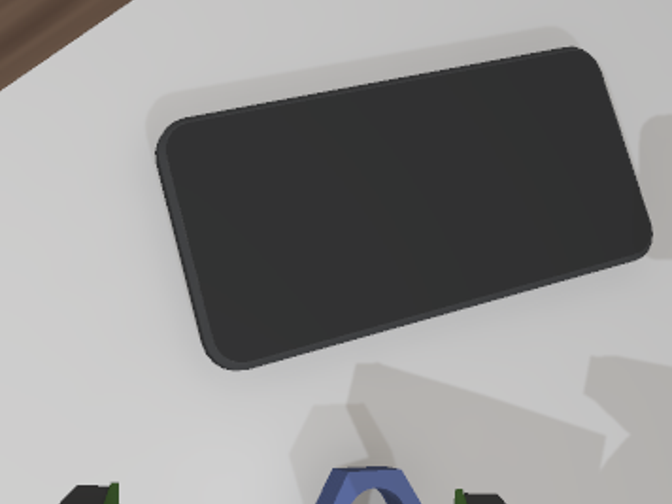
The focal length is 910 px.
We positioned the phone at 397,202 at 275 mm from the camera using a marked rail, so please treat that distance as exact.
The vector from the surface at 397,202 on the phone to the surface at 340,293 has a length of 33 mm.
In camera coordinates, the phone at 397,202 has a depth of 275 mm.
